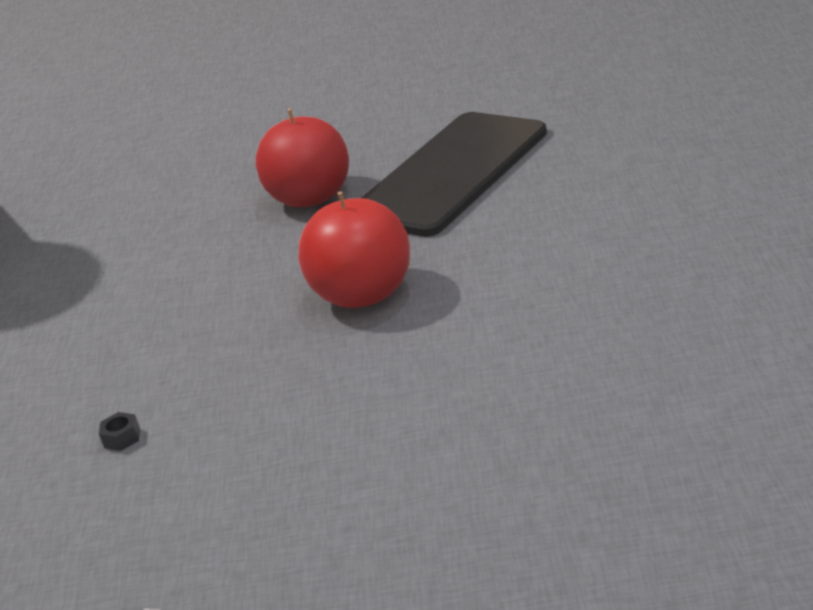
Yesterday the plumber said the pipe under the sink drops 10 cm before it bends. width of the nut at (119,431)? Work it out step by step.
Depth ≈ 75.4 cm
Endpoints: (100, 440), (137, 422)
Apparent span = √((137 - 100)² + (440 - 422)²) = 41 px
Focal length ≈ 1420 px
Physical span = depth × apparent span / focal length = 75.4 × 41 / 1420 = 2.2 cm
